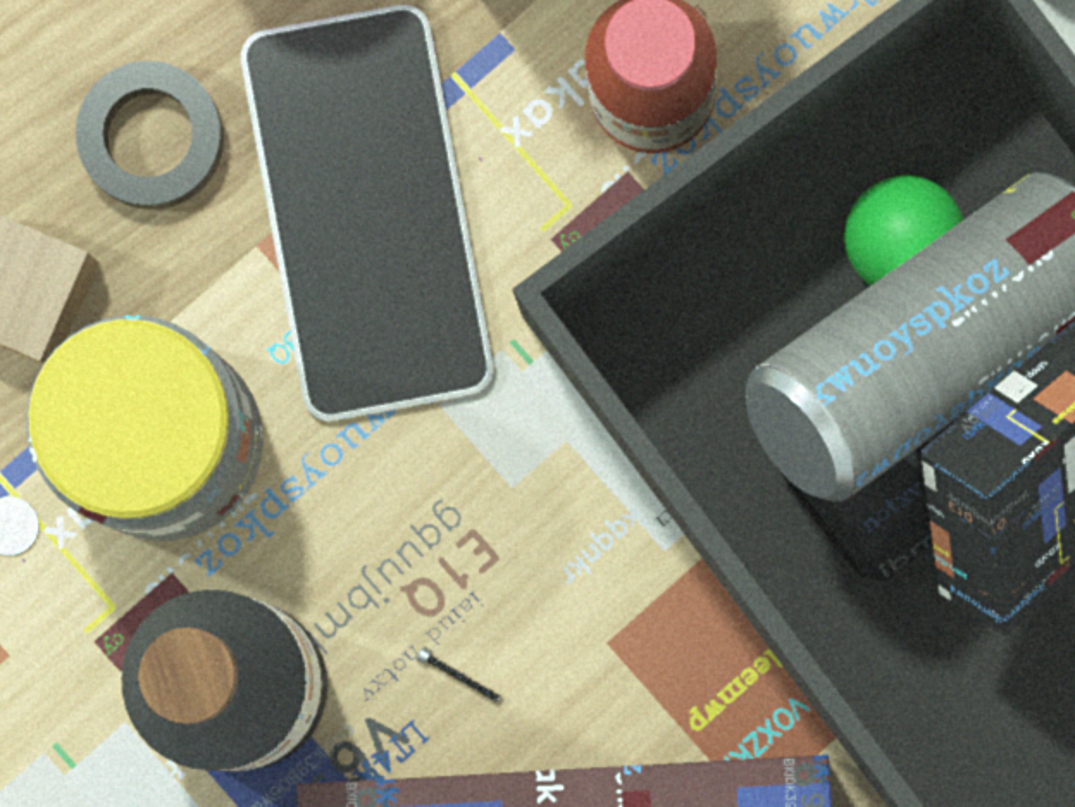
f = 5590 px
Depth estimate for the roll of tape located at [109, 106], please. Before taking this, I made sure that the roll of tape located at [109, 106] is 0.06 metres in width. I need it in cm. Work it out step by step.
Physical size = 6.0 cm (as stated)
Edge pixels: (97, 81), (202, 186)
Size in the image = sqrt((202 - 97)**2 + (186 - 81)**2) = 148 px
Depth = focal length * physical size / size in the image = 5590 * 6.0 / 148 = 226.6 cm
